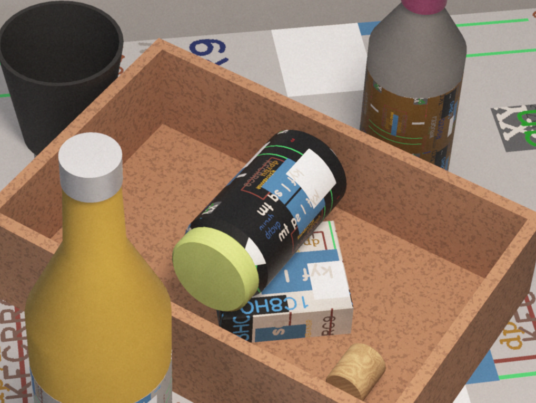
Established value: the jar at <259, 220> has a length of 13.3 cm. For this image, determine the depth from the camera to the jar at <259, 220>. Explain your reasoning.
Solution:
Physical span: about 13.3 cm (from the question)
Opposite edges: (190, 294), (329, 147)
Span in the image = sqrt((329 - 190)^2 + (294 - 147)^2) = 202 px
Focal length: about 1780 px
Depth = focal length * physical span / span in the image = 1780 * 13.3 / 202 = 117.2 cm
